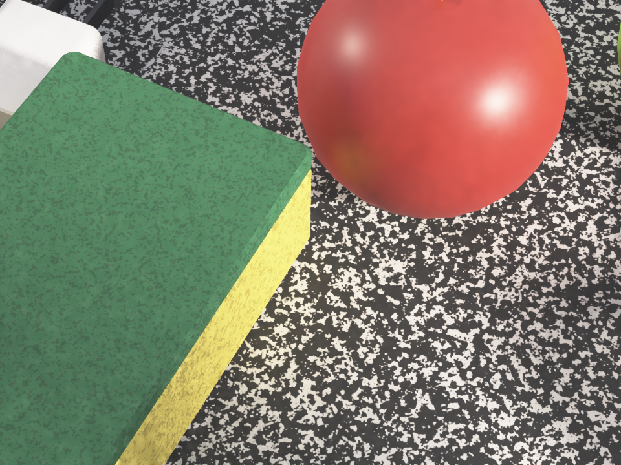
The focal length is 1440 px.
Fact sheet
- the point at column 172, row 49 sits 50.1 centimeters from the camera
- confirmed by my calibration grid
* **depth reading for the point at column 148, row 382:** 37.4 centimeters.
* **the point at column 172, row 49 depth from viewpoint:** 50.1 centimeters.
